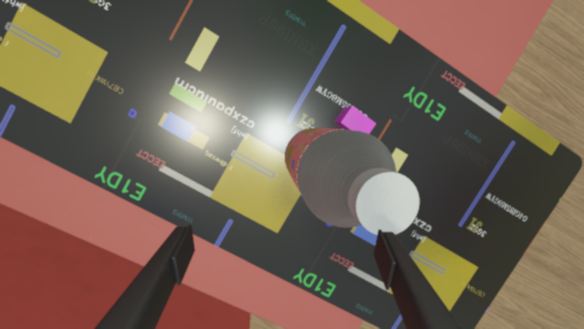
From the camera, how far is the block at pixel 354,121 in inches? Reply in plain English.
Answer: Estimated at 11.8 in.
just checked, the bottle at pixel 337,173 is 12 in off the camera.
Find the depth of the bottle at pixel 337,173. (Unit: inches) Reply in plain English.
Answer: The camera is 12 in from the bottle at pixel 337,173.
